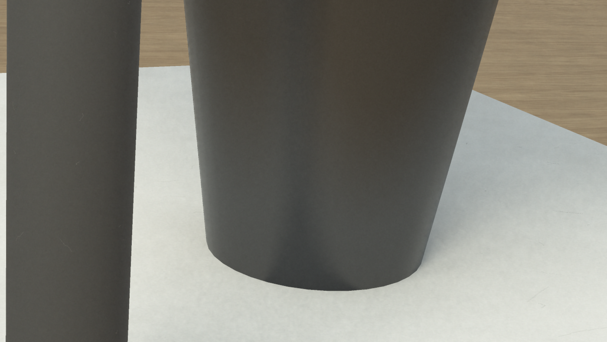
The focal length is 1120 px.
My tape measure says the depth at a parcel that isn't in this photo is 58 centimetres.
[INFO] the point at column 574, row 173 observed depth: 37.2 centimetres.
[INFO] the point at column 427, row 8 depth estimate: 23.9 centimetres.
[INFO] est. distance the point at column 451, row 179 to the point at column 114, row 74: 21.2 centimetres.
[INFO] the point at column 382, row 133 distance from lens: 24.9 centimetres.
